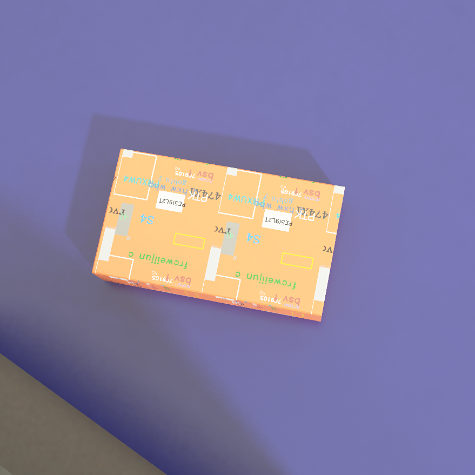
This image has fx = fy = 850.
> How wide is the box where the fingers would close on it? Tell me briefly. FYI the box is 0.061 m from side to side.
No need to estimate: it's 0.061 m.
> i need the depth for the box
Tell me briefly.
0.382 m.
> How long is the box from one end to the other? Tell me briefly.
0.104 m end to end.
